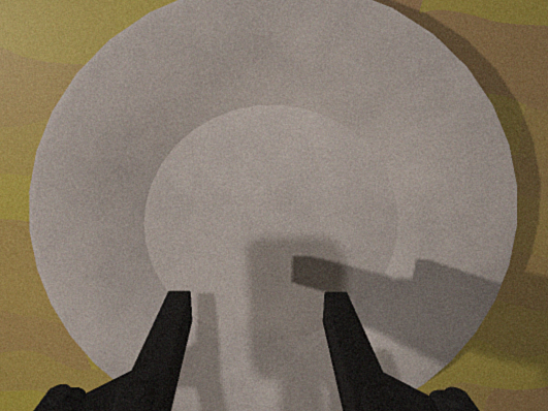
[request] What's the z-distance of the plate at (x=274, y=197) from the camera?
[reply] around 175 mm
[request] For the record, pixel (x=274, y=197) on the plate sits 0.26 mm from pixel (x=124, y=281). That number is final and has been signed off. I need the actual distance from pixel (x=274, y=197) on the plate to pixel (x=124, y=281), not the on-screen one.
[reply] That 0.26 mm doesn't fit this picture. I'd estimate 68 mm.
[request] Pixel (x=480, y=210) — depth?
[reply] around 167 mm
